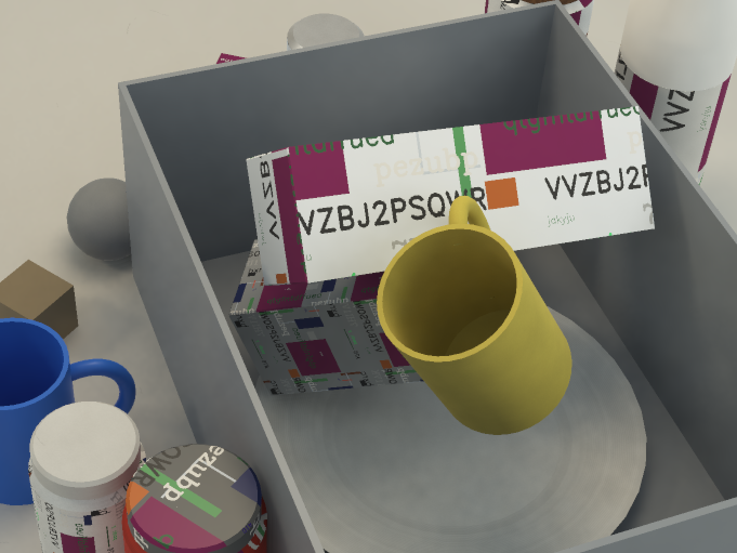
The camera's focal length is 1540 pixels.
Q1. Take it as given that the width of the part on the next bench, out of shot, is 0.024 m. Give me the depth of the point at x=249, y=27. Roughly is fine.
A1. ~1.27 m

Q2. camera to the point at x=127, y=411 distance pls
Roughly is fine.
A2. ~0.94 m

